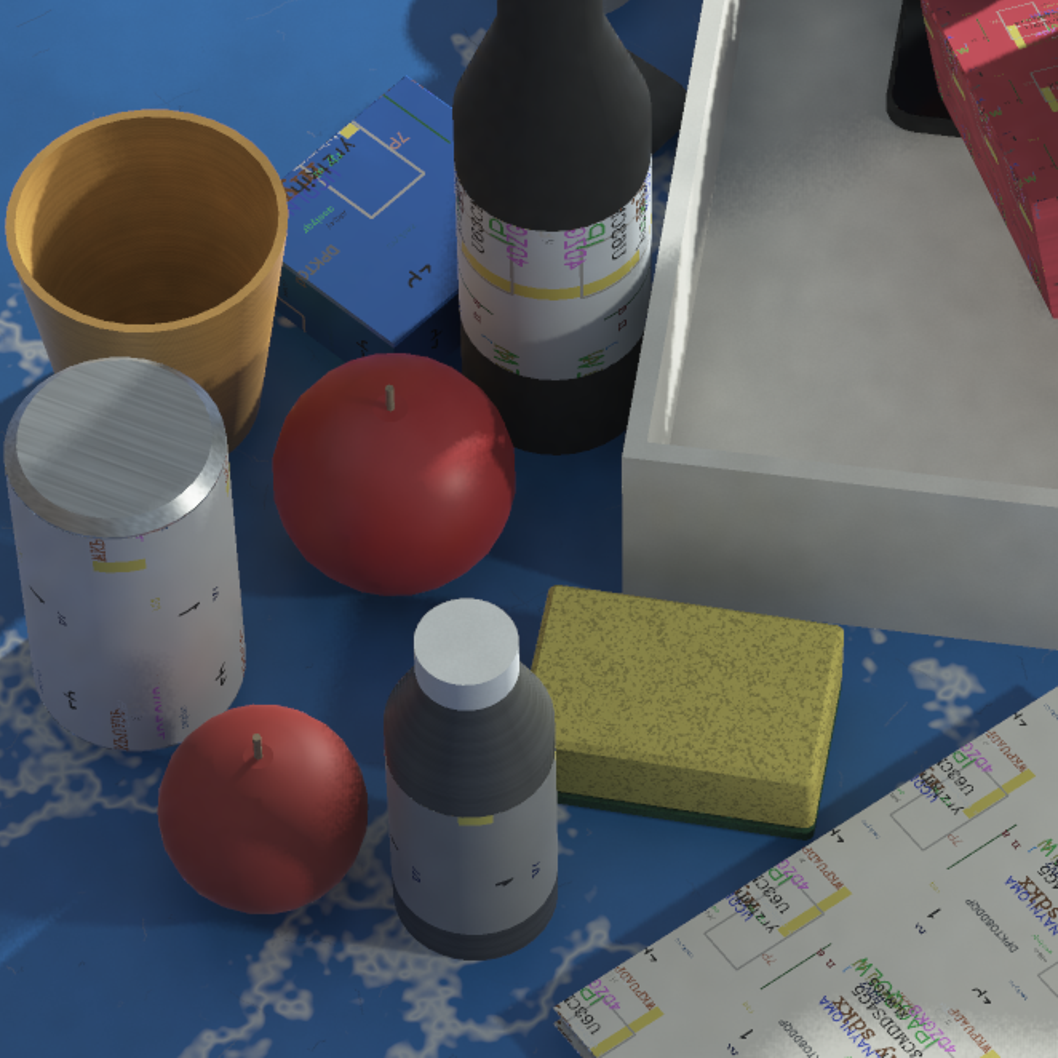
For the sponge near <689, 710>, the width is 9 centimetres.
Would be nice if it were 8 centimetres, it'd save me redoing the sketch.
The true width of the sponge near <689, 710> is 9 centimetres.
